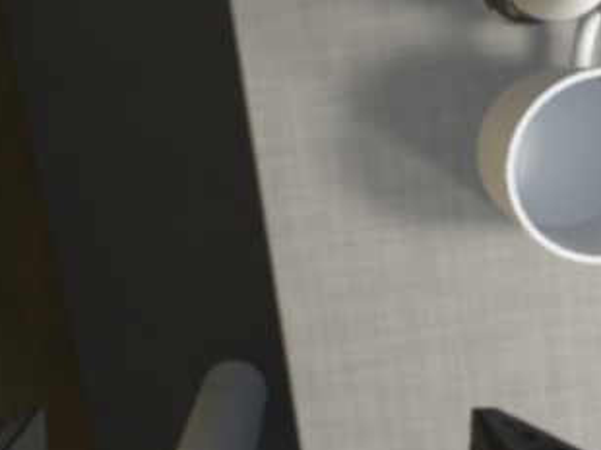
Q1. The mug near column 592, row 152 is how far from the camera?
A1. 45.5cm

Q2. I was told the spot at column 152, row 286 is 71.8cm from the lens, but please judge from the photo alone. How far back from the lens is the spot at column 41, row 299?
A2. 106.6cm

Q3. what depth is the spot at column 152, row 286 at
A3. 114.2cm

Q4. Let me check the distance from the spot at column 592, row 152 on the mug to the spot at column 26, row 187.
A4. 79.7cm

